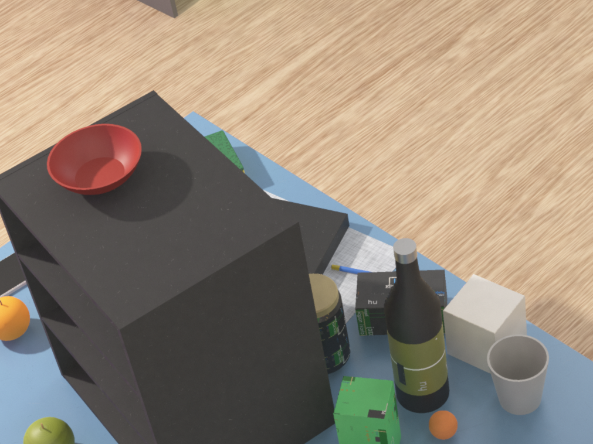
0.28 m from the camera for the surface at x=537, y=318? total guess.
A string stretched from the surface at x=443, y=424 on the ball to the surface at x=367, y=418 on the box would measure 0.14 m.
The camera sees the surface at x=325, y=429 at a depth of 2.19 m.
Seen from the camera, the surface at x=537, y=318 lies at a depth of 3.09 m.
